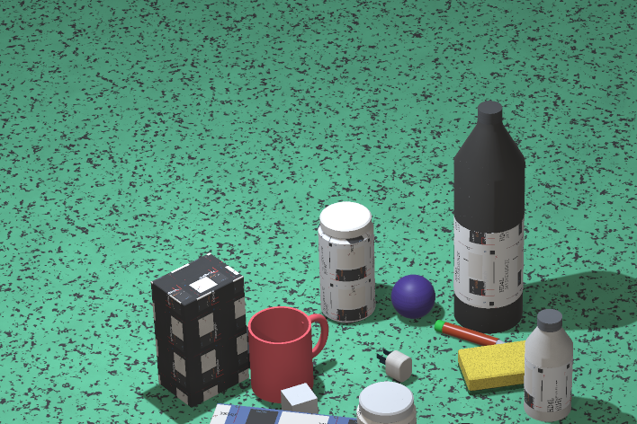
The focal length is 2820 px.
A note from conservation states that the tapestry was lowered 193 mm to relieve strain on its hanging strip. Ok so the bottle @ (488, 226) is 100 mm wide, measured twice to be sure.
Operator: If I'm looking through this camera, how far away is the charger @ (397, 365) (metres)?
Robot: 4.01
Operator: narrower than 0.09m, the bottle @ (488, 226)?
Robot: No.
